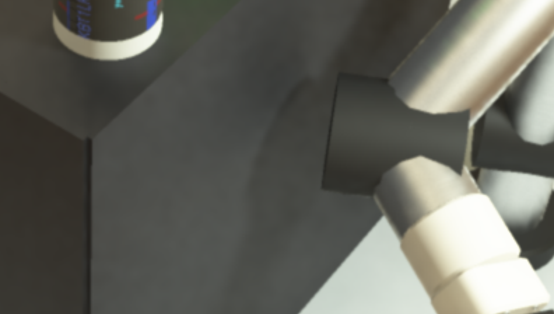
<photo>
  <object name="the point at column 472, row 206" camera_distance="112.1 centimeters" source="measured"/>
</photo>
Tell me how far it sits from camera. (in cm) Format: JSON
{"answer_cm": 112.1}
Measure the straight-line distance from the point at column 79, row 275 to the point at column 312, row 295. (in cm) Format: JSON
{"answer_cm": 49.3}
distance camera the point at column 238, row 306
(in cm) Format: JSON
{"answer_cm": 131.8}
